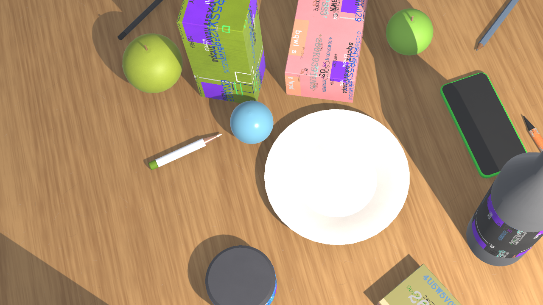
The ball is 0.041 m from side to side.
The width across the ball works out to 0.041 m.
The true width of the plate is 0.137 m.
